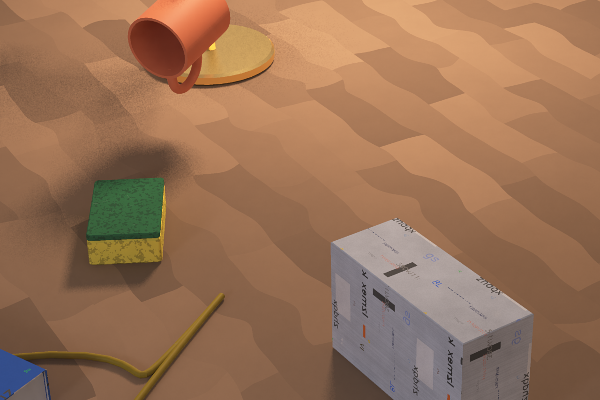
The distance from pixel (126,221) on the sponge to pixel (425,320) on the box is 36.2 centimetres.
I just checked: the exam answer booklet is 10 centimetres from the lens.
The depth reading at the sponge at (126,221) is 129.3 centimetres.
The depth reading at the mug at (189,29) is 139.8 centimetres.
